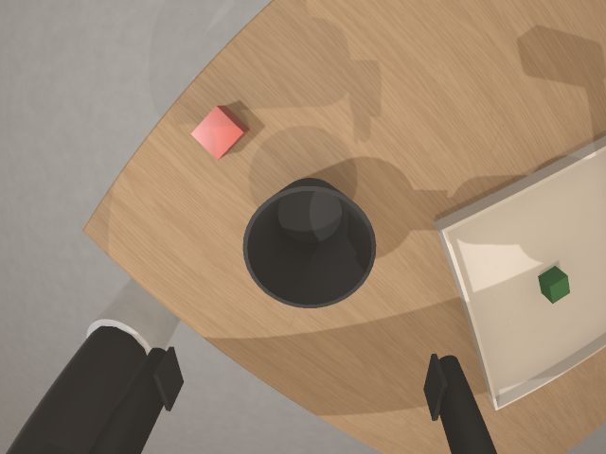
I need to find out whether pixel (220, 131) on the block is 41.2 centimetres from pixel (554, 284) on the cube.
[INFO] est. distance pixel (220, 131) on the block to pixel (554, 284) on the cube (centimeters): 34.9
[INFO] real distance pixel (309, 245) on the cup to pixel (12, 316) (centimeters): 209.8
